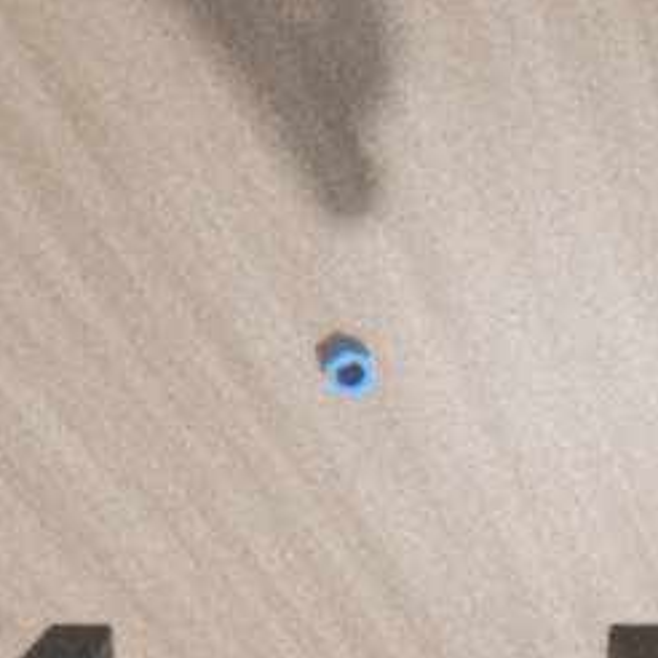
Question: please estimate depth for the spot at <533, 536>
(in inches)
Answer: ~8.4 inches.

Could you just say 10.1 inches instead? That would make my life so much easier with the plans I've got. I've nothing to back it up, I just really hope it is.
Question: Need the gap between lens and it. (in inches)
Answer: ~8.4 inches.

